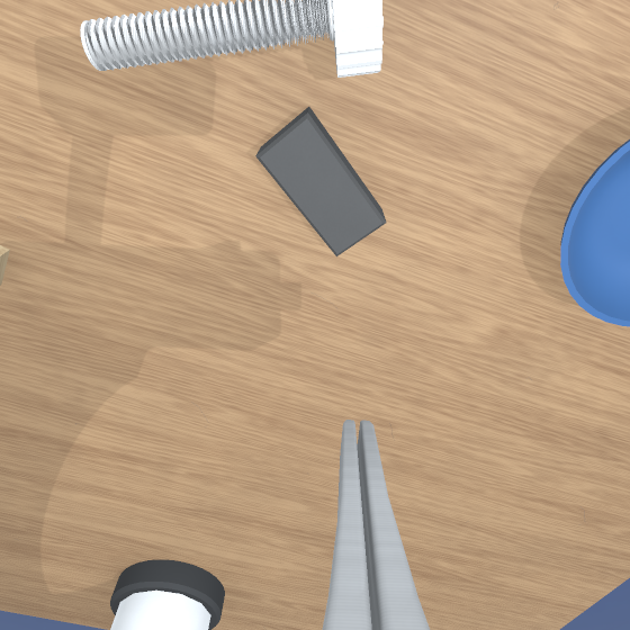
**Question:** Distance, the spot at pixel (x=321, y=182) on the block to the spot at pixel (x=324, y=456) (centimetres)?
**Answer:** about 18.4 cm

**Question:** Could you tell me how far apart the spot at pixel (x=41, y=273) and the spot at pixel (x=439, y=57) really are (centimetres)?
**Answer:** about 20.9 cm

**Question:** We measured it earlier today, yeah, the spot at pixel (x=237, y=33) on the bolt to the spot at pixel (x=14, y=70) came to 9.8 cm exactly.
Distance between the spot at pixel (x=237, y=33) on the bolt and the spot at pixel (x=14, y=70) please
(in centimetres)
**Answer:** 9.8 cm

